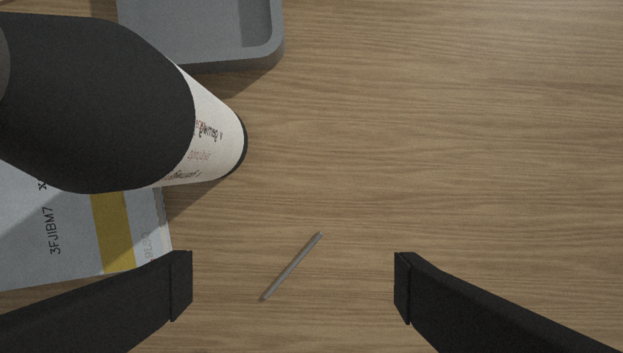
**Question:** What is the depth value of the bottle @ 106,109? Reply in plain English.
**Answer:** About 75 mm from the camera.

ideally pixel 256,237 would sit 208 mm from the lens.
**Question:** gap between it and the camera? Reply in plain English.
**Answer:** Its depth is about 215 mm.

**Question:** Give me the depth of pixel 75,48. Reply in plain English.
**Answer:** I'd estimate 70 mm.

